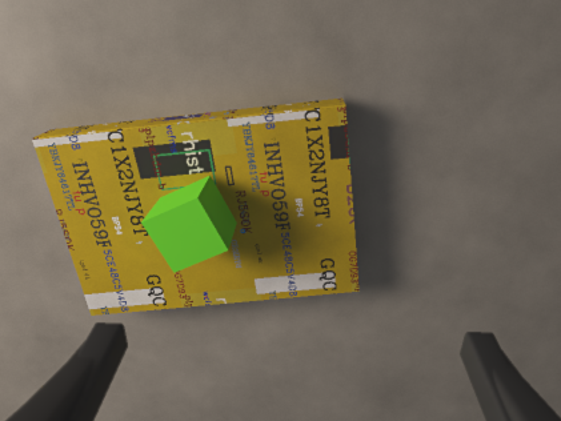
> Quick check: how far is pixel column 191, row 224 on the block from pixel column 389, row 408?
23.6 cm
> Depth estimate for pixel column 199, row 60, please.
25.5 cm
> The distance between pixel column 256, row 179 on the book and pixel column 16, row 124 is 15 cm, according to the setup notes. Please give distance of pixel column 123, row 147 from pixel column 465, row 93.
20.1 cm
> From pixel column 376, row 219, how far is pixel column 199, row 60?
14.7 cm
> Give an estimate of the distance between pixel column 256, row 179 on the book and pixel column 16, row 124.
15 cm
